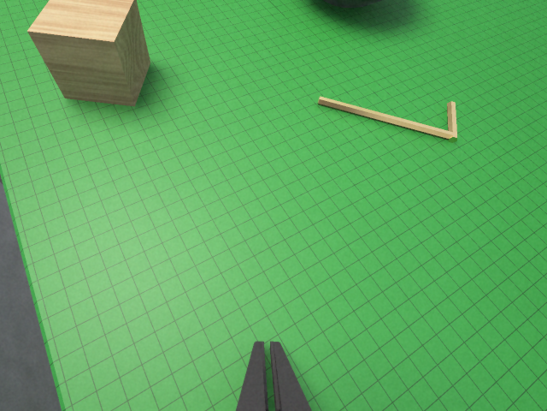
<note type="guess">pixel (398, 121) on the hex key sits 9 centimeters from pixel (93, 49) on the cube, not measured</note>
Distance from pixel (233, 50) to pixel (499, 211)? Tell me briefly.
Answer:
Just about 18.8 centimeters.
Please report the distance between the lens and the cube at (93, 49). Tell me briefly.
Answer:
Looks like 14.5 centimeters.
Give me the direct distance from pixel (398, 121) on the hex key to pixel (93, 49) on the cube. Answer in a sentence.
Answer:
They're about 17.1 centimeters apart.
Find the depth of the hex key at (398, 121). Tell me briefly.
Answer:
19.3 centimeters from the camera.
